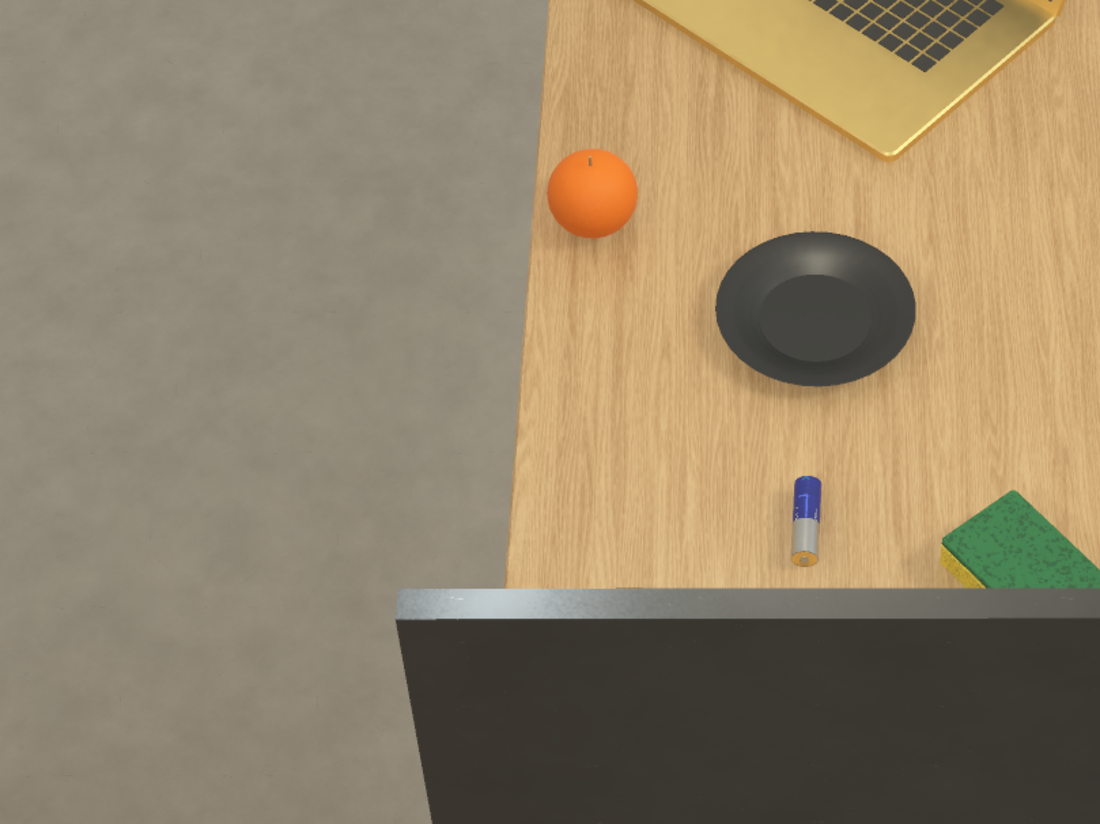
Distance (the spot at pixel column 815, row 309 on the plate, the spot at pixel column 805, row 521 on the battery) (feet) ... 0.7
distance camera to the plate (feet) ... 7.3
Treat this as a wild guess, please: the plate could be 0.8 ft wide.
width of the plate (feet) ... 0.5
